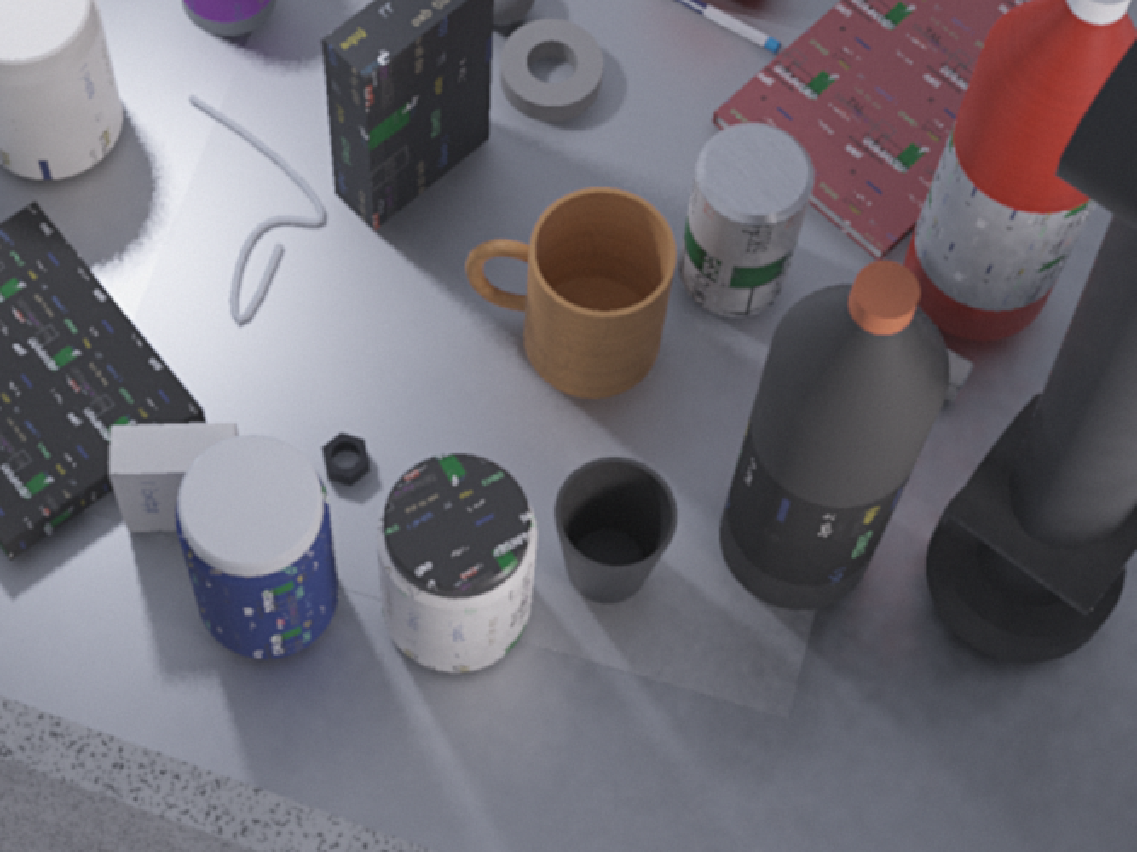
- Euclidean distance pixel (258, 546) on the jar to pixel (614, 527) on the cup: 0.24 meters
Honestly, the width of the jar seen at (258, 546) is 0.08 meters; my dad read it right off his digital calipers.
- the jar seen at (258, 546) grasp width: 0.08 meters
